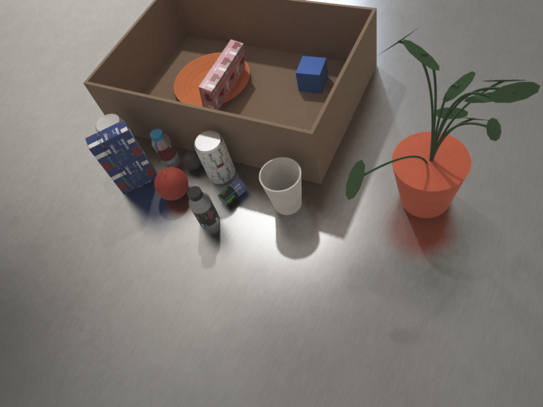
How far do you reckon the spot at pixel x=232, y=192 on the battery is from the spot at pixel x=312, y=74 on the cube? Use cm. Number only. 36.6
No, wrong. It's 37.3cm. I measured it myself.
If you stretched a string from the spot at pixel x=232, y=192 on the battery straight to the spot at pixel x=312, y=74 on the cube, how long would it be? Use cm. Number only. 37.3
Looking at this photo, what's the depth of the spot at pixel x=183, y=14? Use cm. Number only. 142.7
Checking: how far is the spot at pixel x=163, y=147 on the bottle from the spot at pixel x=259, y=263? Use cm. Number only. 38.5
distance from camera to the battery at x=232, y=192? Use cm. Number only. 109.9
